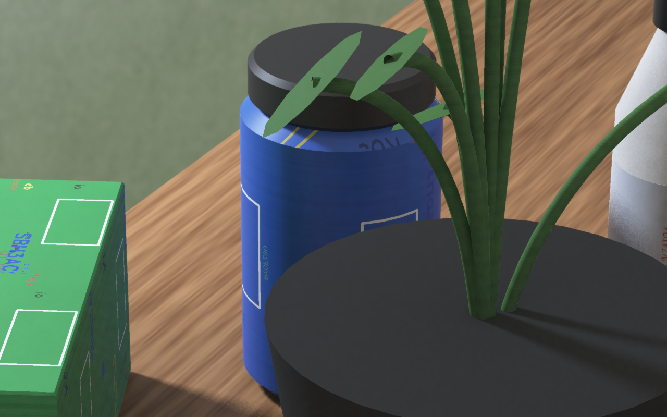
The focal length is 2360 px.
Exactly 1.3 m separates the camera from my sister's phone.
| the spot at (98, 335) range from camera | 0.743 m |
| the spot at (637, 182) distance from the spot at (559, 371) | 0.167 m |
